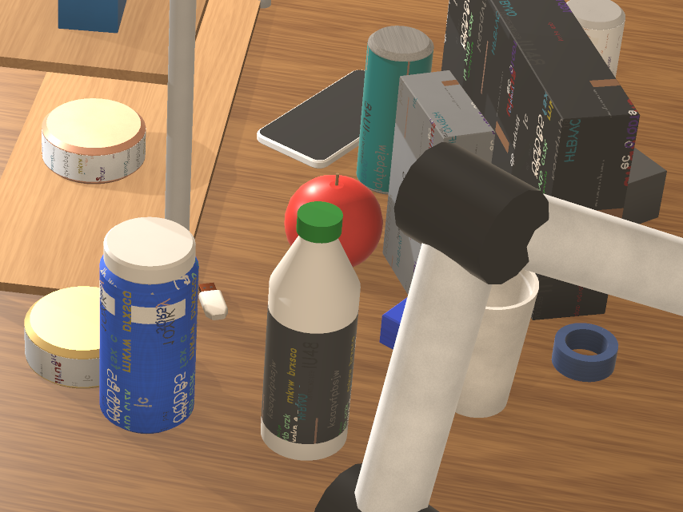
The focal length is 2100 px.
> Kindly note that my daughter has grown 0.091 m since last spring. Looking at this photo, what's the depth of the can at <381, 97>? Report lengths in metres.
1.68
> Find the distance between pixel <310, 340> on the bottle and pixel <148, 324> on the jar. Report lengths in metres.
0.11
